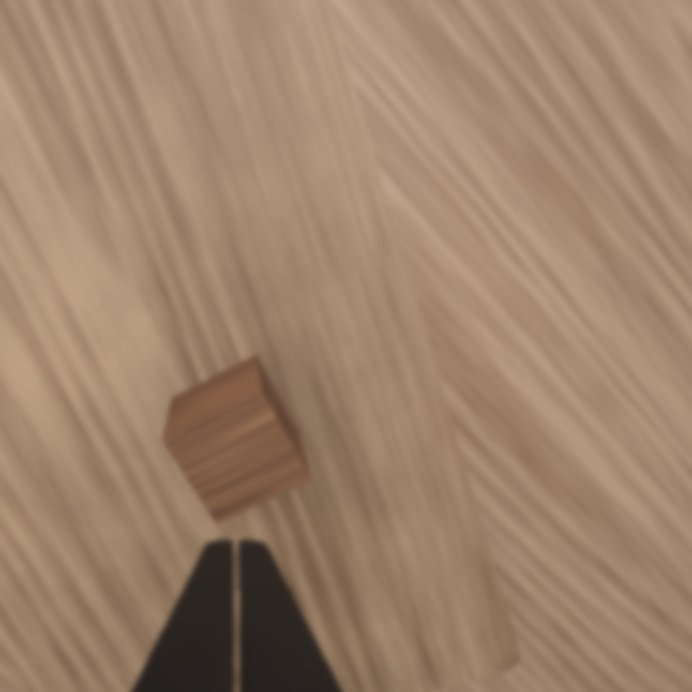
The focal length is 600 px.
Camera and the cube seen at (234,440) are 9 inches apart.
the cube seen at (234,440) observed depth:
9 inches
